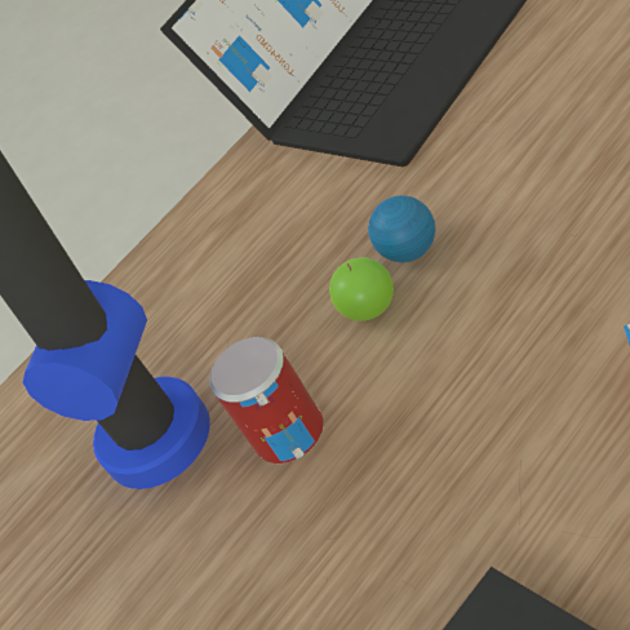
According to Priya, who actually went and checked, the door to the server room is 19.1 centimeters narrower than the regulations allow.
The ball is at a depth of 124.4 centimeters.
